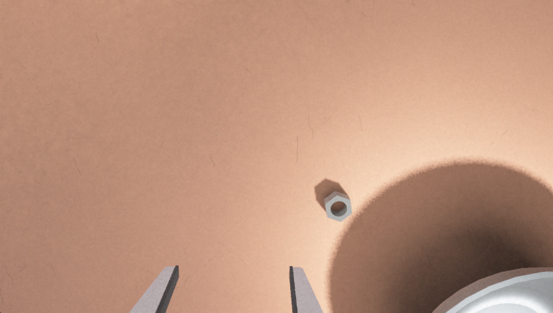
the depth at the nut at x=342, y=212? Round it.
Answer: 9 inches.
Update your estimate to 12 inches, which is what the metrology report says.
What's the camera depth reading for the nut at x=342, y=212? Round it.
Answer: 12 inches.
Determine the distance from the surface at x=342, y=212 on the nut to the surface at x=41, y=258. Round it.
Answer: 9 inches.
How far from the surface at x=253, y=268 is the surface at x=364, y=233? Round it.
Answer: 3 inches.
